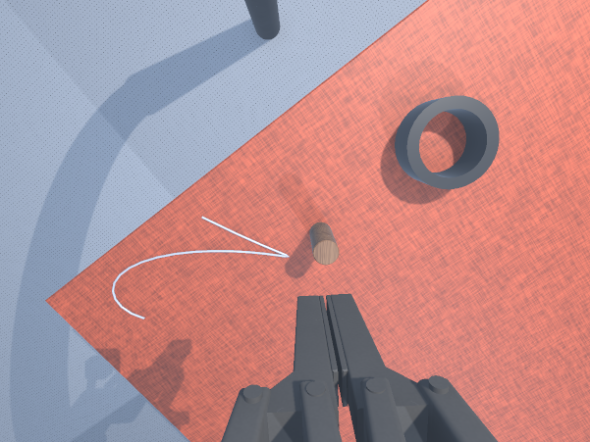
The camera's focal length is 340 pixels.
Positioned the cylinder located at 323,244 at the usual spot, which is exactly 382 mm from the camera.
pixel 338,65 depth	1258 mm
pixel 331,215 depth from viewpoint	455 mm
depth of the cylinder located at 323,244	382 mm
